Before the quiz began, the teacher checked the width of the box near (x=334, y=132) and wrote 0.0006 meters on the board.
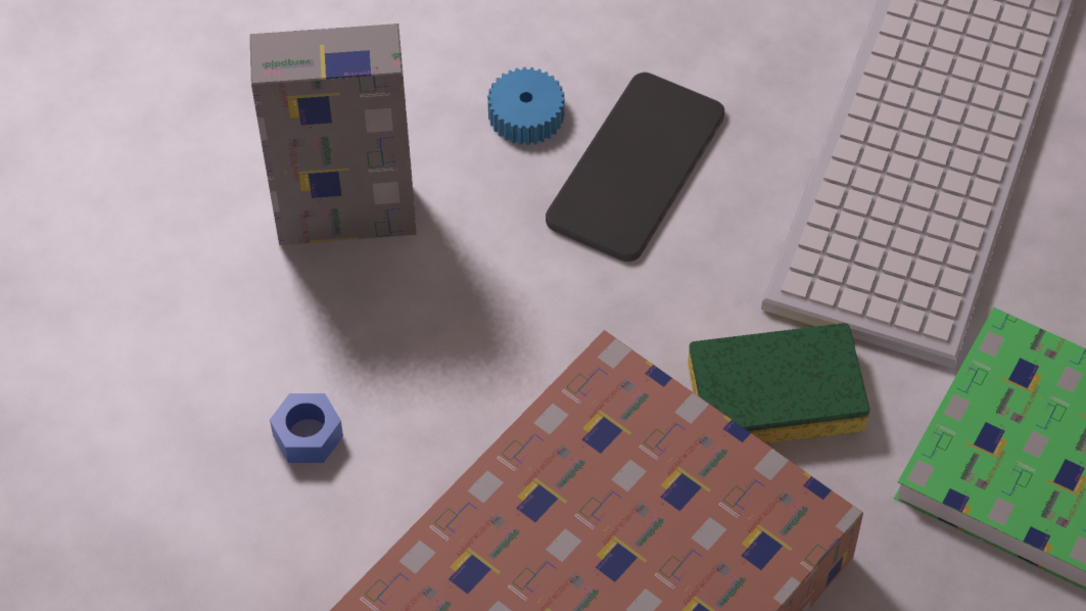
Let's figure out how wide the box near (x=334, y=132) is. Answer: 0.0006 meters can't be right. It looks like about 0.09 meters.
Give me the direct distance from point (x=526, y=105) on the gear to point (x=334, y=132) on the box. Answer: 0.18 meters
